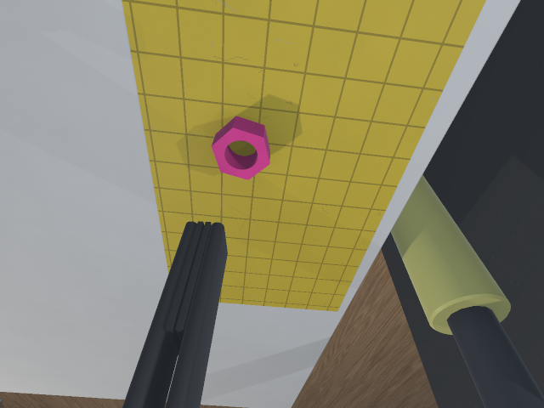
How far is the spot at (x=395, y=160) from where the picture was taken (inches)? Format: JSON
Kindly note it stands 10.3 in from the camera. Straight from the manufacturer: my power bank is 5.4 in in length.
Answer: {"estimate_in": 10.3}
